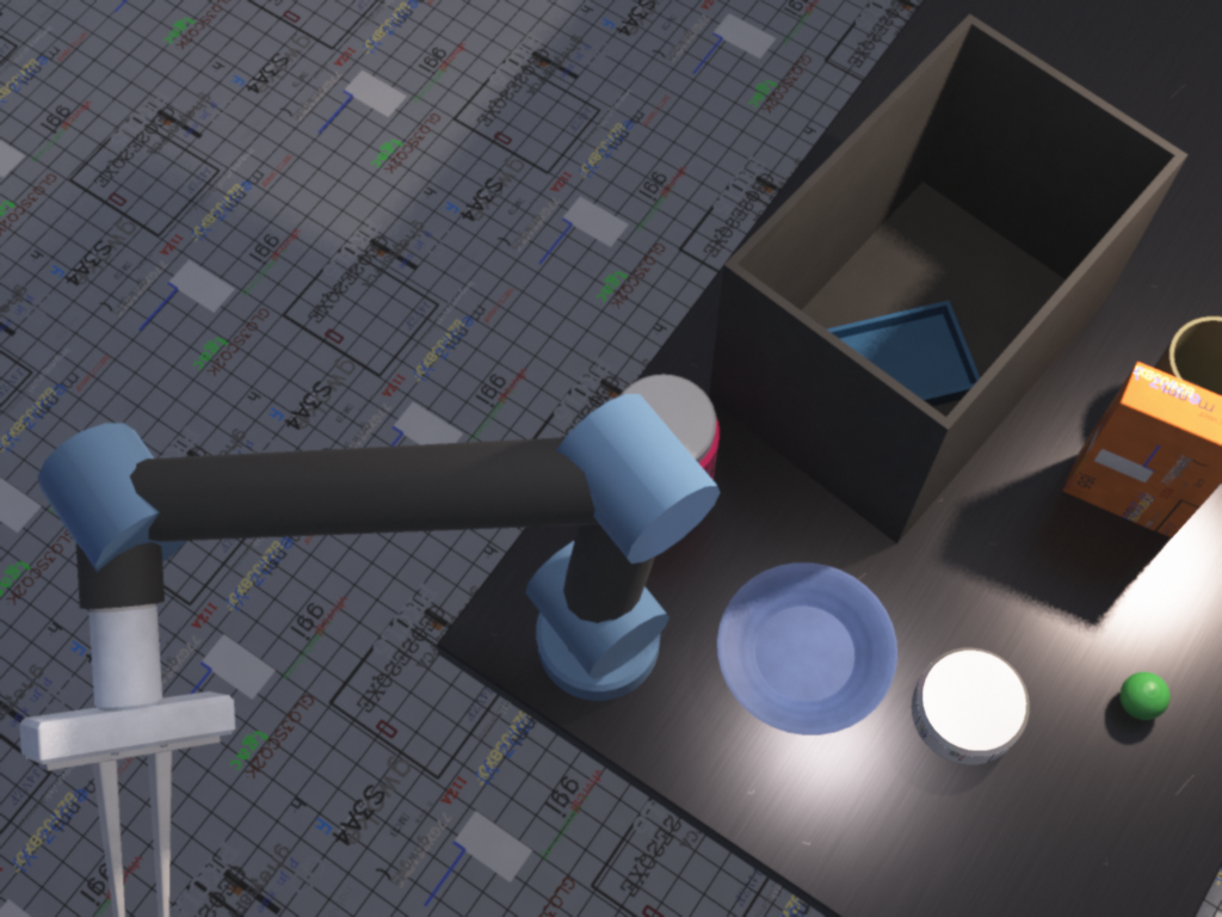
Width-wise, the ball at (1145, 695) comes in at 1.4 in.
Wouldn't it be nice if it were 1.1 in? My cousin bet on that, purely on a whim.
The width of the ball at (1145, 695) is 1.4 in.
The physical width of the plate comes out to 5.5 in.
